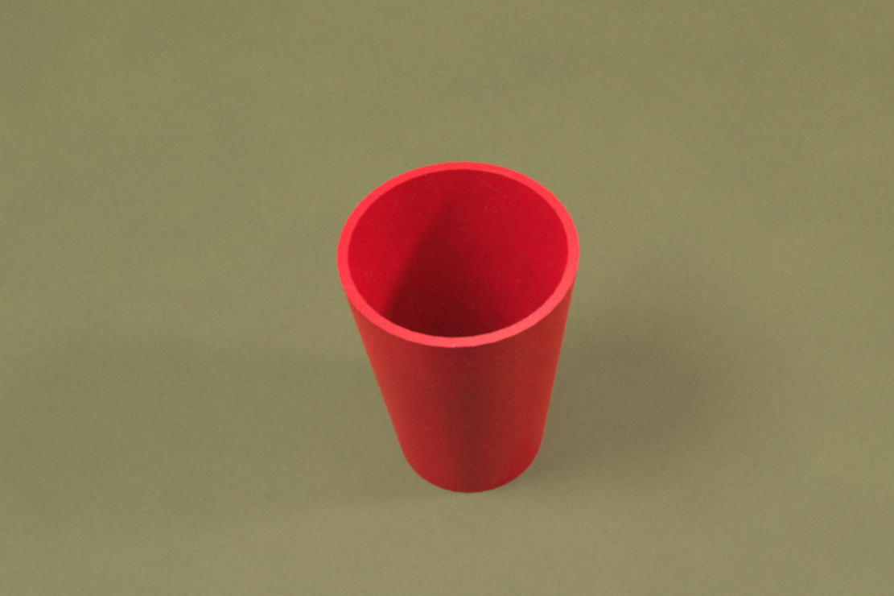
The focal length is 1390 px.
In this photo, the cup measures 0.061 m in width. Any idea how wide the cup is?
0.061 m
